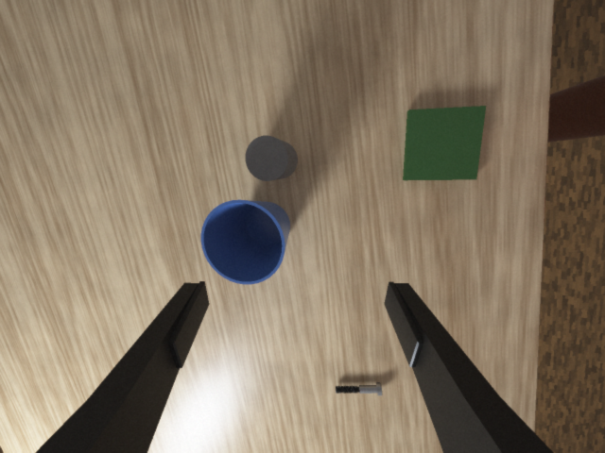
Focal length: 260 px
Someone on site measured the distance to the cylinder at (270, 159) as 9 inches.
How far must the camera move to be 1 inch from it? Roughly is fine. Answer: 8 inches
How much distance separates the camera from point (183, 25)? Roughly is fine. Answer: about 10 inches
